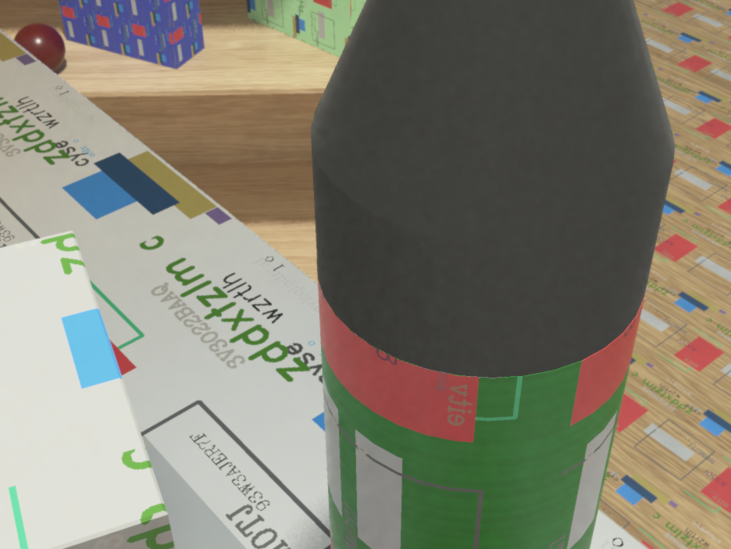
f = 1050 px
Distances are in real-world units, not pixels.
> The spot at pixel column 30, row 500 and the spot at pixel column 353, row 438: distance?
Somewhere around 0.093 m.
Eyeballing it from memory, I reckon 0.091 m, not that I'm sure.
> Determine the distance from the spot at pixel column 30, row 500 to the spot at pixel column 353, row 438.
~0.093 m
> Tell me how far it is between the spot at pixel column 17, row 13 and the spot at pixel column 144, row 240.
It comes to 0.935 m.
